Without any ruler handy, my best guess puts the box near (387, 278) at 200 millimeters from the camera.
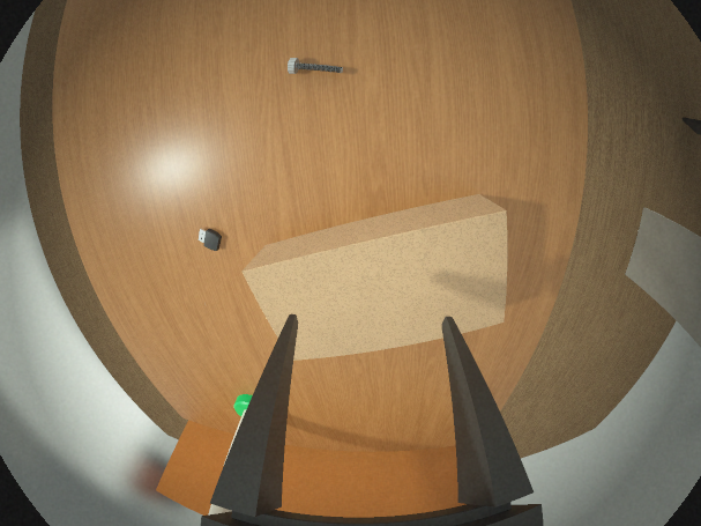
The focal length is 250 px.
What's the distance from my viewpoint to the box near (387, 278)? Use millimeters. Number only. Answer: 185
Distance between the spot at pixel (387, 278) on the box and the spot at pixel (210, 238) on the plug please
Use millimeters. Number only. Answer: 184
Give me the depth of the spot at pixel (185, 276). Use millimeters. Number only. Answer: 273
